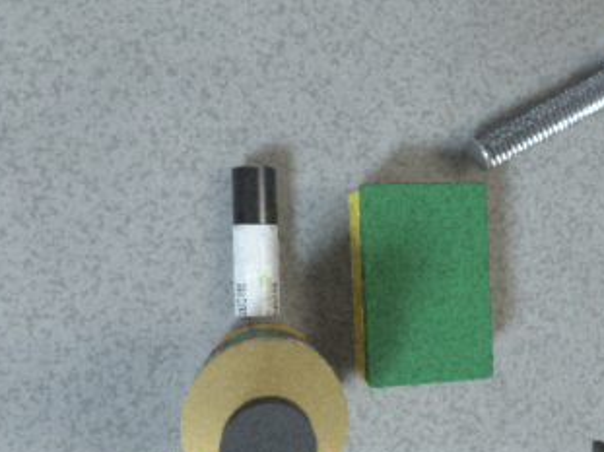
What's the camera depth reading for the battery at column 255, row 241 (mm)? 301 mm
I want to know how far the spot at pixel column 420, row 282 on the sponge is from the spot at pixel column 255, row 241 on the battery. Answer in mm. 78 mm
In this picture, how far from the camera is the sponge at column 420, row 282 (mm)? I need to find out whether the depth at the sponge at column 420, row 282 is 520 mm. 289 mm
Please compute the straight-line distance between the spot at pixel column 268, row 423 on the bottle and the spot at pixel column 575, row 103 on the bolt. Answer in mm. 227 mm
